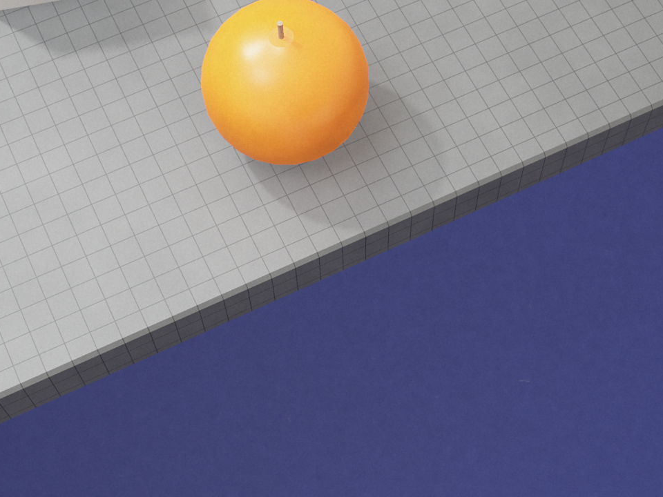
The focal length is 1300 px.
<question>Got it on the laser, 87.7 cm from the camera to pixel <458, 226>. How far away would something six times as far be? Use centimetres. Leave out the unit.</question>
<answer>526.2</answer>
